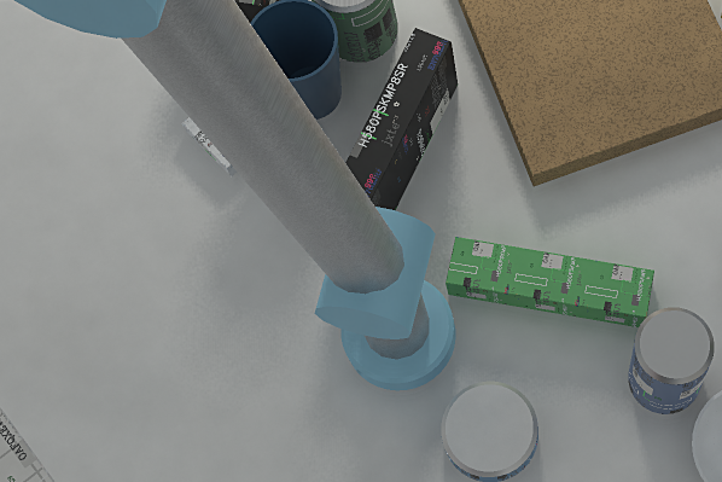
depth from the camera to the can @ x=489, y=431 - 1.24 m
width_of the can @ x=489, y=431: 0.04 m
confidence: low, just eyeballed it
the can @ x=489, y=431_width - 0.08 m
